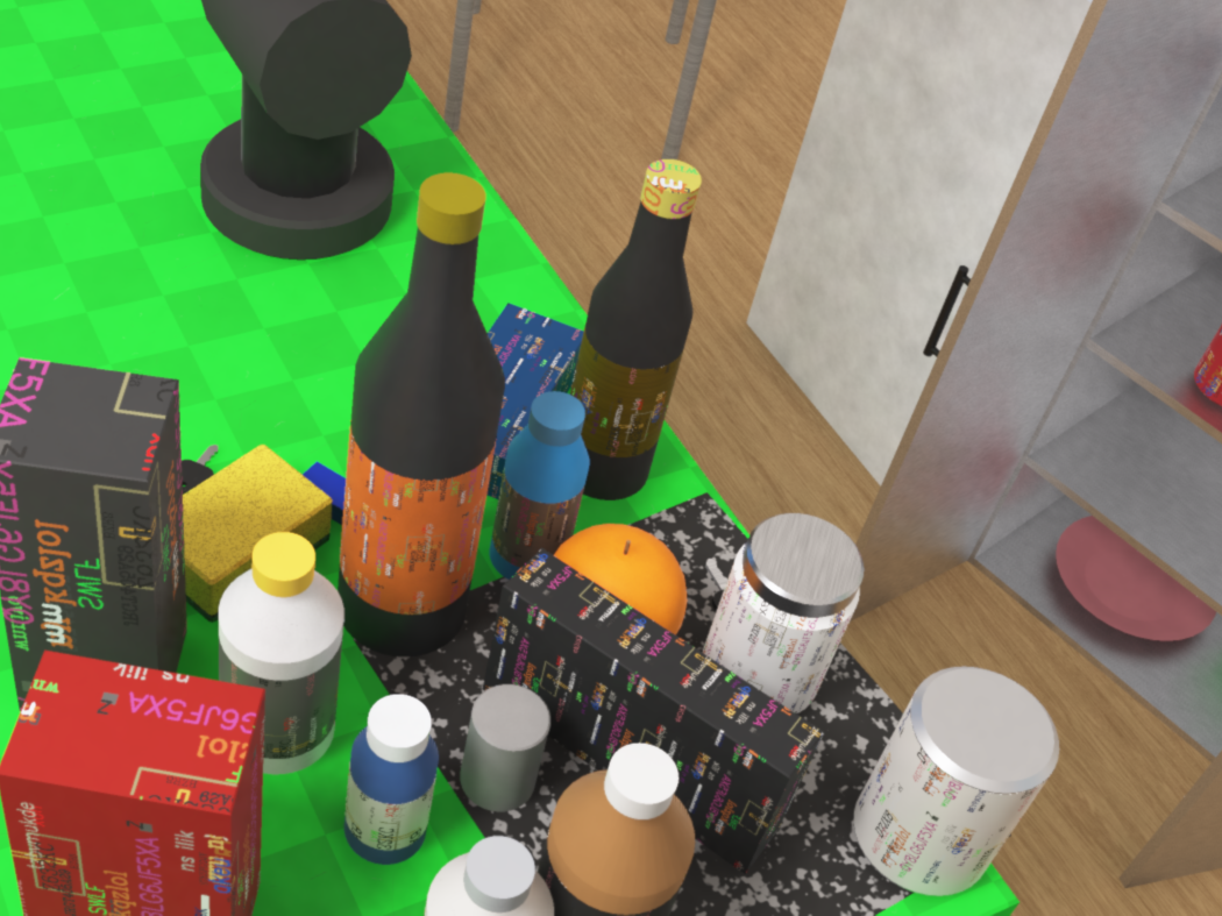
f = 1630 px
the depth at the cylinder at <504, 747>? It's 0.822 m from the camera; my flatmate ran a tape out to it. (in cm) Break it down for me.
Depth = 82.2 cm (from the question)
So the depth is 82.2 cm.
